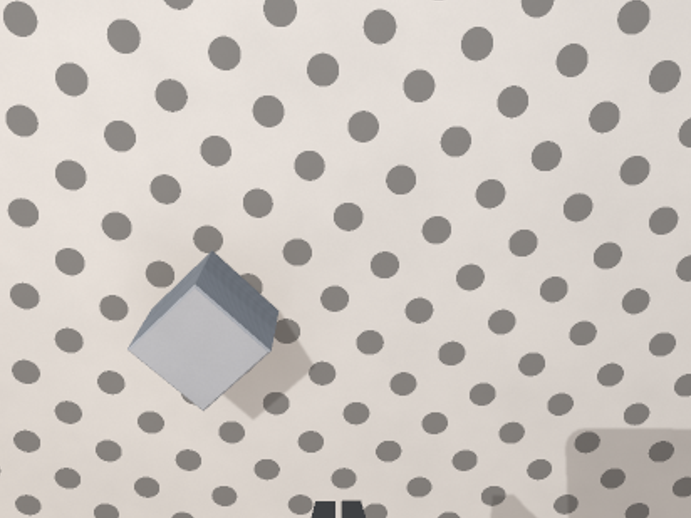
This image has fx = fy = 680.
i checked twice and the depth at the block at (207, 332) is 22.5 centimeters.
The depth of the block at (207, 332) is 22.5 centimeters.
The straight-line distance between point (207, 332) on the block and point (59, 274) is 6.9 centimeters.
